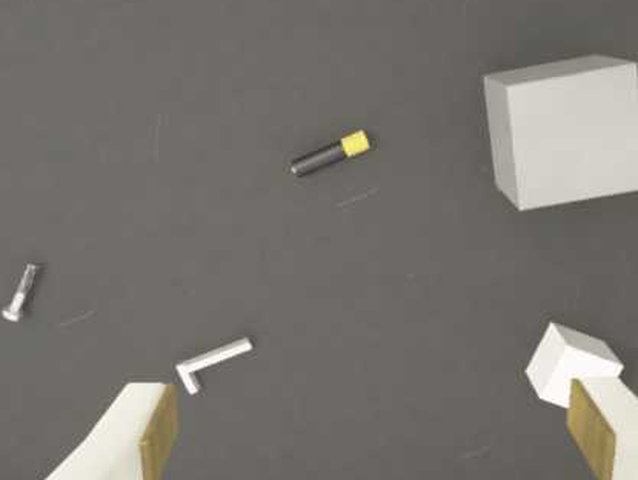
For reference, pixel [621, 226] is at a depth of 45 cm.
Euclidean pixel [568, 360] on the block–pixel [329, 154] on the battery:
18 cm
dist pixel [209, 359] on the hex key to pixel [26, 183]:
15 cm
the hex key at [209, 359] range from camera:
47 cm
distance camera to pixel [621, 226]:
45 cm
